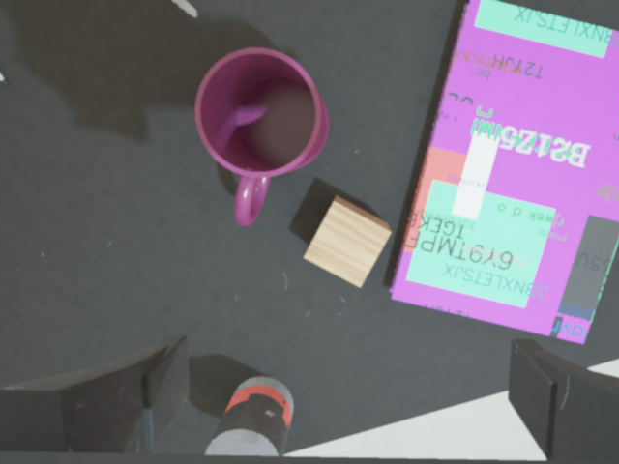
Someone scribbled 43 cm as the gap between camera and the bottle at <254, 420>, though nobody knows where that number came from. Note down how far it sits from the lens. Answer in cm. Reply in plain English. The distance between the lens and the bottle at <254, 420> is 33.7 cm.
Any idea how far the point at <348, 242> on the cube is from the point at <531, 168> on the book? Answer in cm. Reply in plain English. The distance from the point at <348, 242> on the cube to the point at <531, 168> on the book is 14.3 cm.
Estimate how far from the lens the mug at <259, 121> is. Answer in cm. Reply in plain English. The depth of the mug at <259, 121> is 36.4 cm.
